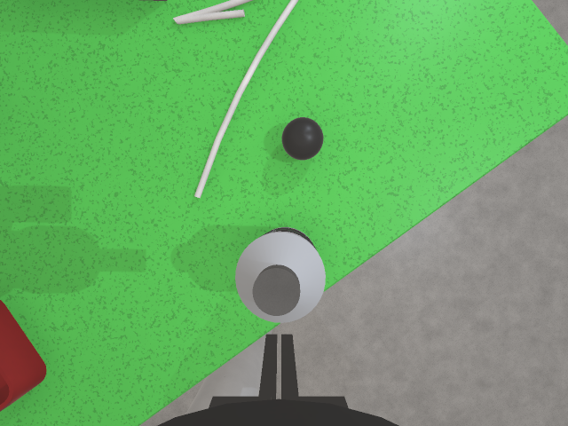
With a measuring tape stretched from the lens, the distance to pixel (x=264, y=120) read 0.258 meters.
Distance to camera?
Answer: 0.258 meters.
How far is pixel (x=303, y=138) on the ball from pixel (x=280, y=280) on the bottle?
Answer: 0.118 meters.
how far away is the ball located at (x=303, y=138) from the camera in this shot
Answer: 0.224 meters.
